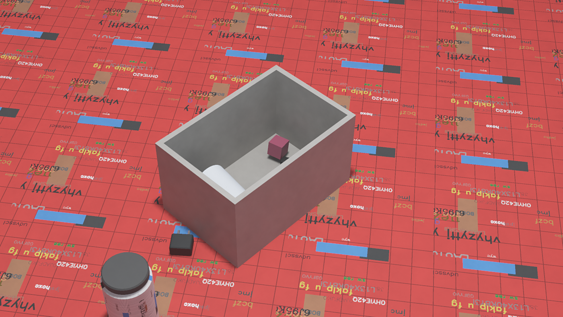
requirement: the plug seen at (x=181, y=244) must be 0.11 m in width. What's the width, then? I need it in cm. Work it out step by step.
Depth: about 150.5 cm
Edge pixels: (170, 242), (193, 243)
Apparent size = sqrt((193 - 170)^2 + (243 - 242)^2) = 23 px
Focal length: about 850 px
Physical size = depth * apparent size / focal length = 150.5 * 23 / 850 = 4.1 cm
